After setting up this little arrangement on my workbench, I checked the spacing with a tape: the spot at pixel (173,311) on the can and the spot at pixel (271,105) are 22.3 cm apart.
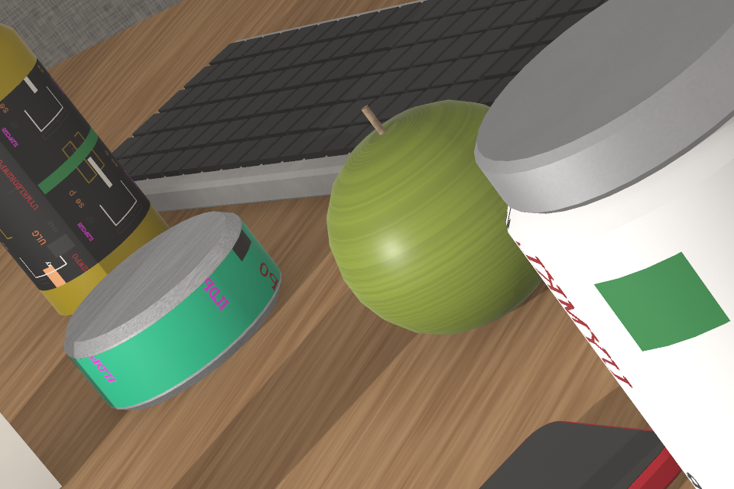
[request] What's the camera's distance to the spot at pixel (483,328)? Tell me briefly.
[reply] That's 82 cm.
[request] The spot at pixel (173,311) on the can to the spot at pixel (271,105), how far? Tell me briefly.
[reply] Using the given value, 22.3 cm.
